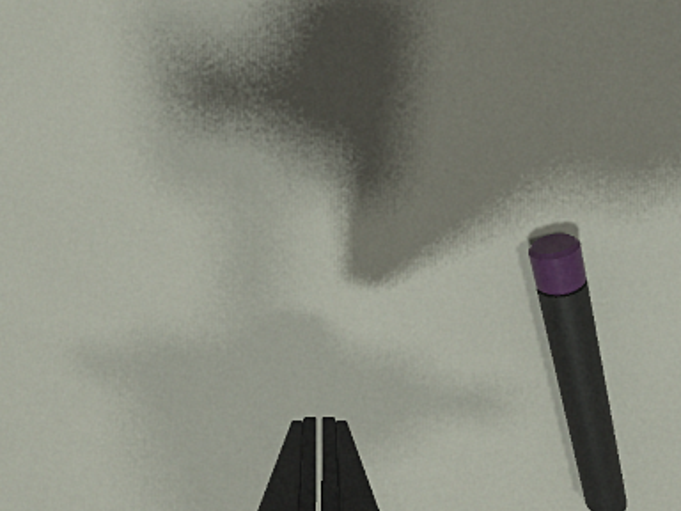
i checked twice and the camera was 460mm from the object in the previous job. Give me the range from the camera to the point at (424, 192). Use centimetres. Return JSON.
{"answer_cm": 12.5}
